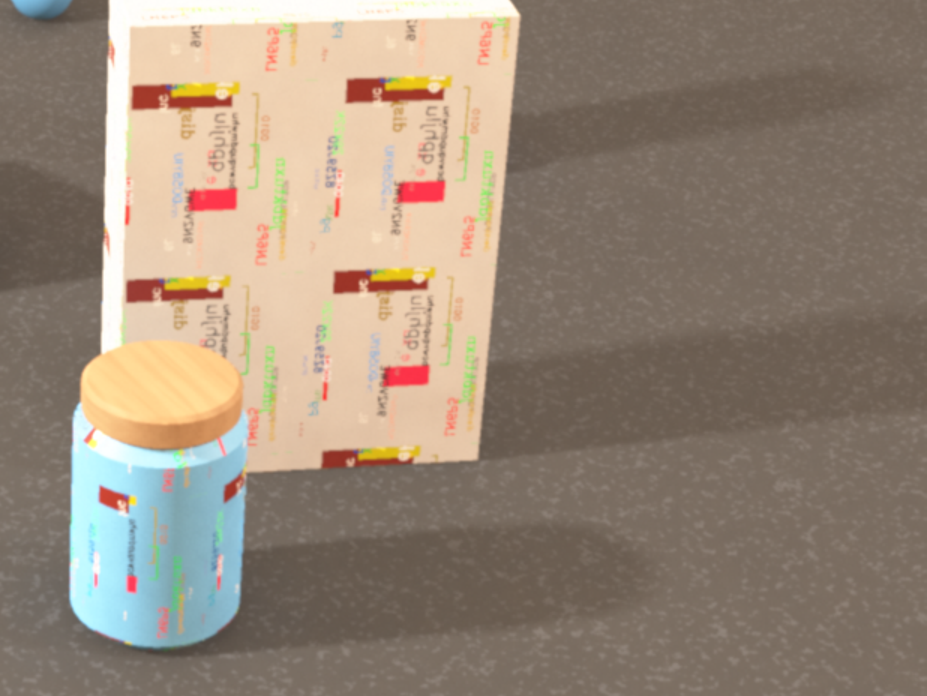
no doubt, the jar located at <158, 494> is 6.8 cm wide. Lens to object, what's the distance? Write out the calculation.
Actual size = 6.8 cm (given)
Opposite edges: (73, 492), (244, 498)
Size in the image = √((244 − 73)² + (498 − 492)²) = 171 px
Focal length ≈ 2540 px
Depth = focal length × actual size ÷ size in the image = 2540 × 6.8 ÷ 171 = 101.0 cm
